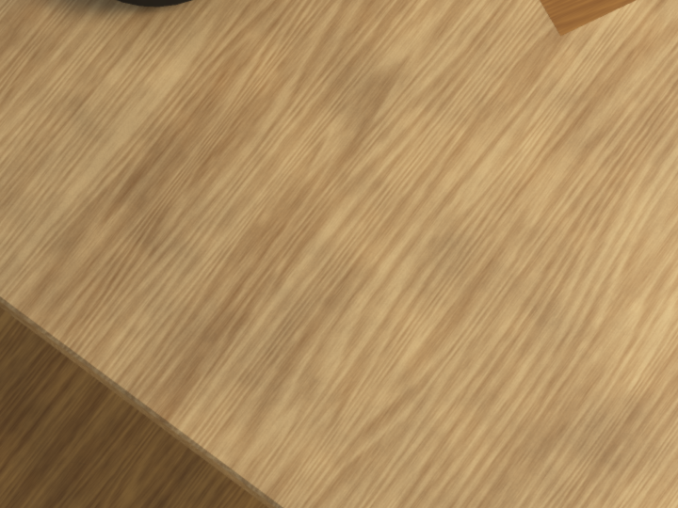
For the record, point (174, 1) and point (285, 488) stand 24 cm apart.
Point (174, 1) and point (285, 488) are 24 cm apart.
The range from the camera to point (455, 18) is 82.8 cm.
